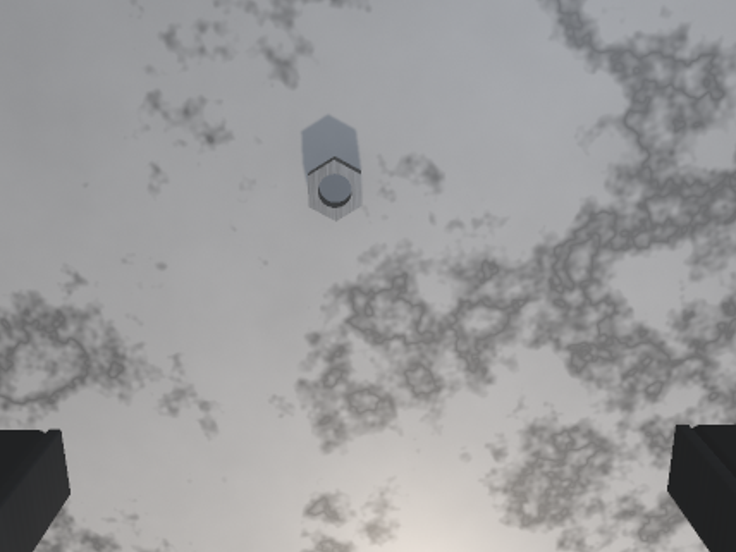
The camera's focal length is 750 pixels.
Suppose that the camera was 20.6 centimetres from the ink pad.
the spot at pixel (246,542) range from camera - 43 centimetres
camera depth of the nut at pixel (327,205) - 36.3 centimetres
